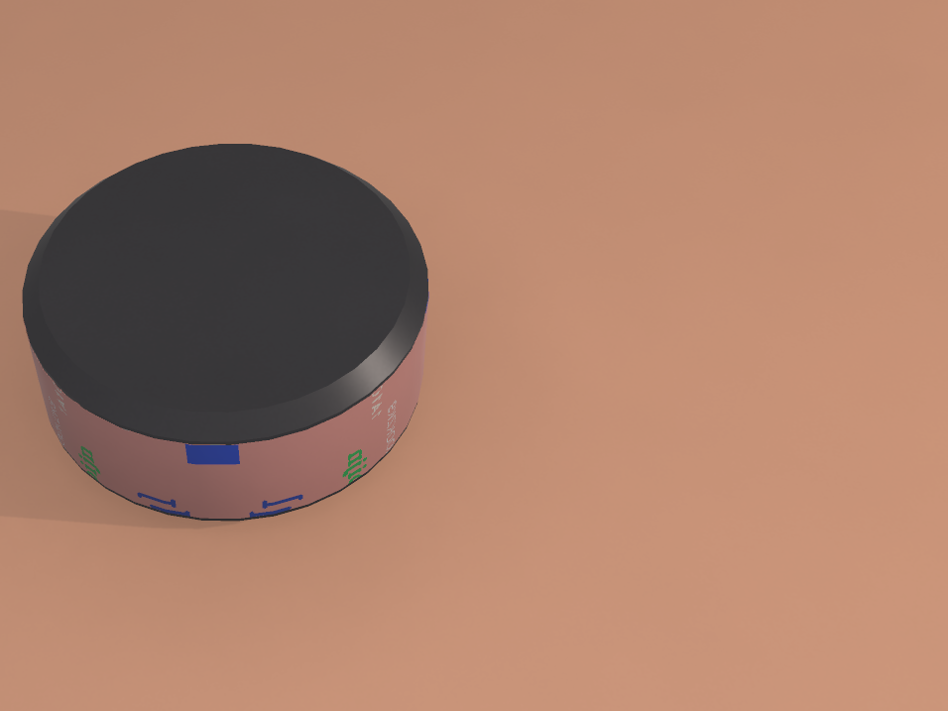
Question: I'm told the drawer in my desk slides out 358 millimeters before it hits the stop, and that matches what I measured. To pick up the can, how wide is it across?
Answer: In reality, the can is 81 millimeters wide.

